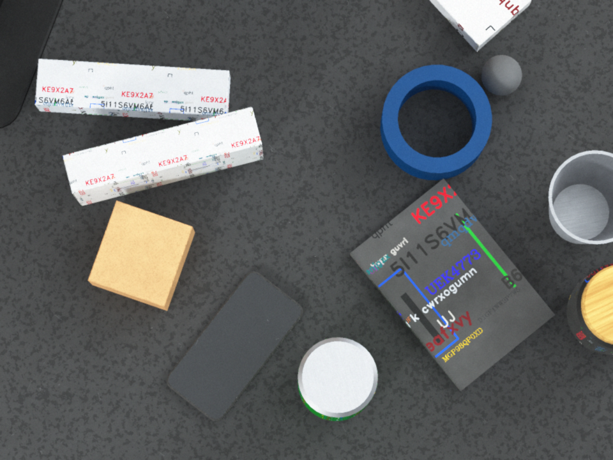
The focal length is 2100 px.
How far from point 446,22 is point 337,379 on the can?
39 cm
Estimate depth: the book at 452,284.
205 cm
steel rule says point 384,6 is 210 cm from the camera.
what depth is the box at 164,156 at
199 cm
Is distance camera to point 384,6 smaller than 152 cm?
nope
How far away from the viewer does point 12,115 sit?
208 cm
